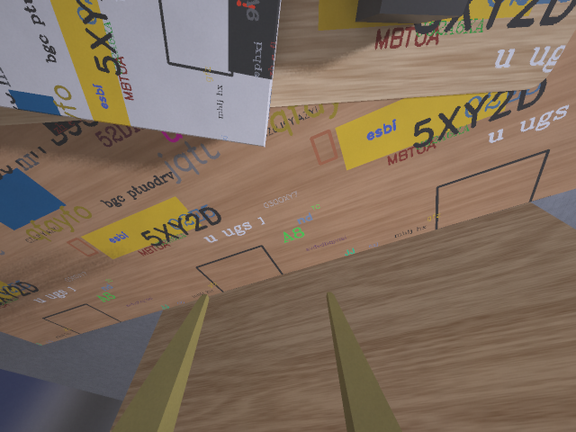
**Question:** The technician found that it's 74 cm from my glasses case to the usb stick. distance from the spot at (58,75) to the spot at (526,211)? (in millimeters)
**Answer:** 676

